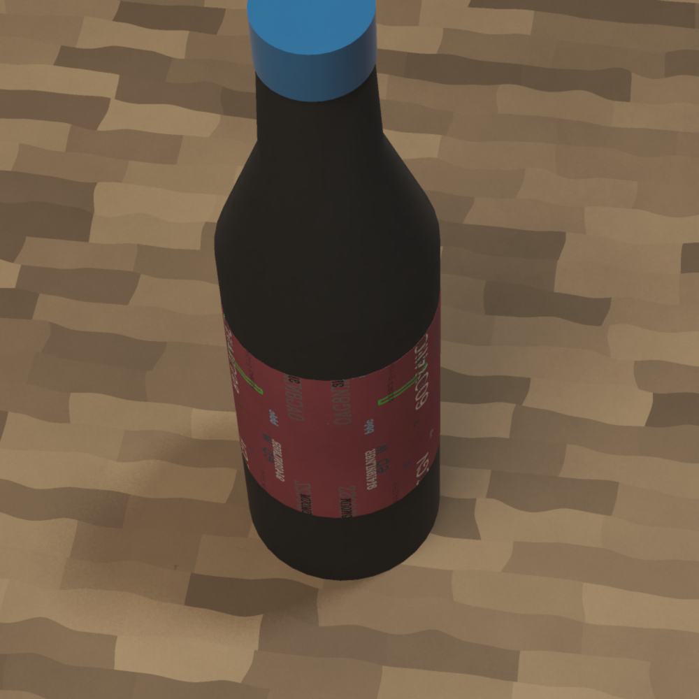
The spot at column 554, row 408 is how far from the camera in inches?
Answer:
29.8 in.
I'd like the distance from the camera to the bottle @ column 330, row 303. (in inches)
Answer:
23.8 in.
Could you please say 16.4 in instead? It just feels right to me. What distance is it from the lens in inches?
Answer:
23.8 in.
